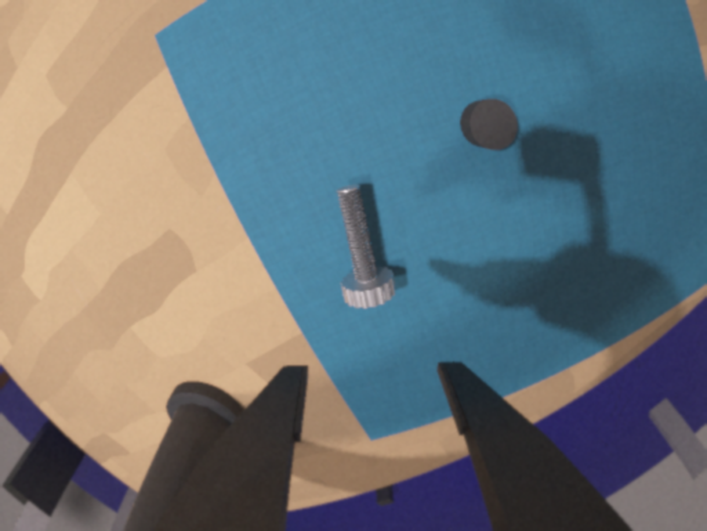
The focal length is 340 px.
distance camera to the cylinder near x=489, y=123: 193 millimetres
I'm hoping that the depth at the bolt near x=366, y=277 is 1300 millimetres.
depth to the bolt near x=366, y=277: 232 millimetres
